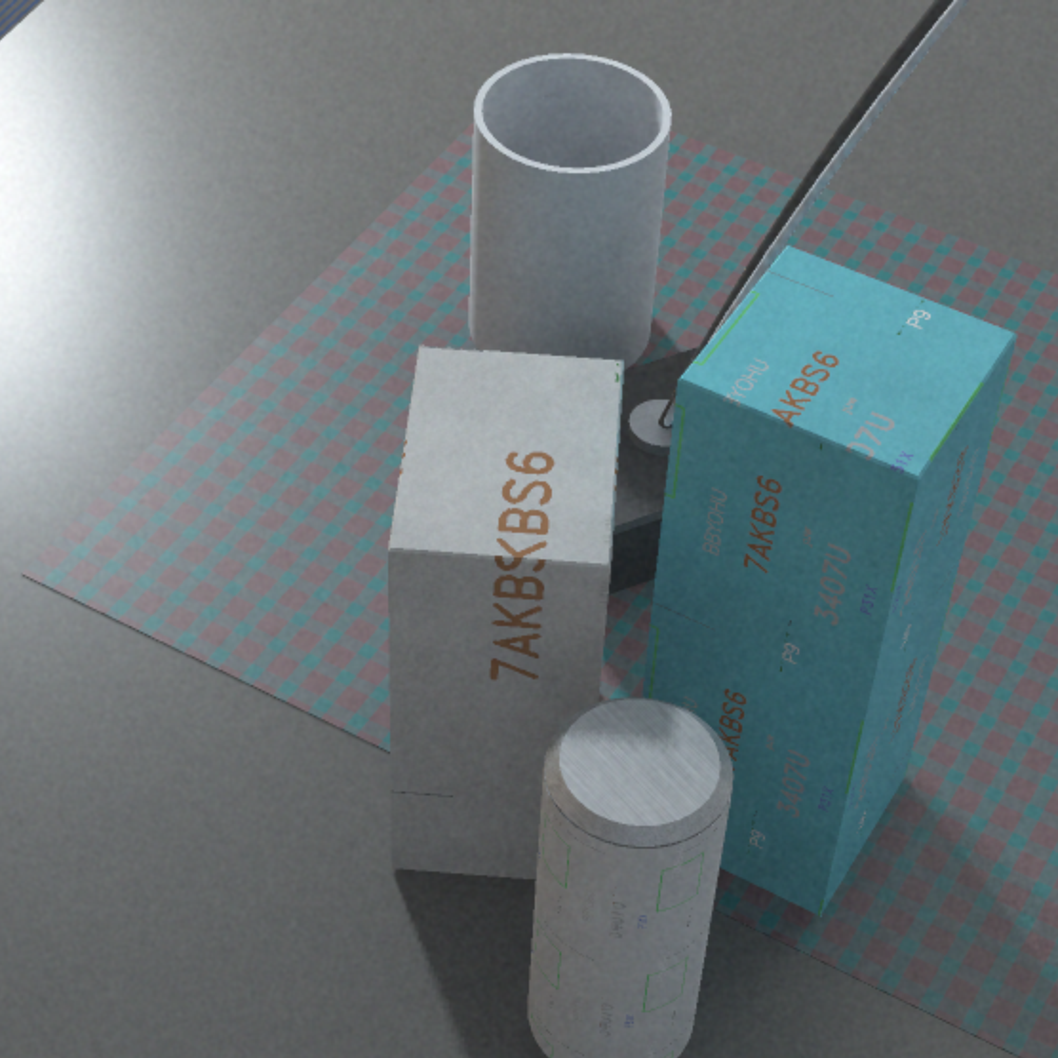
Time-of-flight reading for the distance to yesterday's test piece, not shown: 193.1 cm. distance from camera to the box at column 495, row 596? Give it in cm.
approx. 68.7 cm
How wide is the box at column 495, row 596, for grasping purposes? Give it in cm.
approx. 6.4 cm
